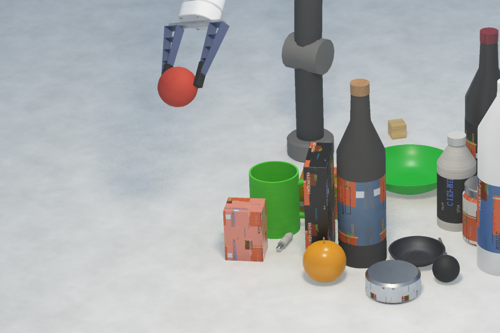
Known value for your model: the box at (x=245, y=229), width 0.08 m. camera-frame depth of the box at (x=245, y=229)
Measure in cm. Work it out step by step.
Real size ~ 8.0 cm (from the question)
Edge pixels: (224, 230), (266, 228)
Size in the image = sqrt((266 - 224)**2 + (230 - 228)**2) = 42 px
Focal length ~ 2220 px
Distance from the camera = focal length * real size / size in the image = 2220 * 8.0 / 42 = 422.9 cm
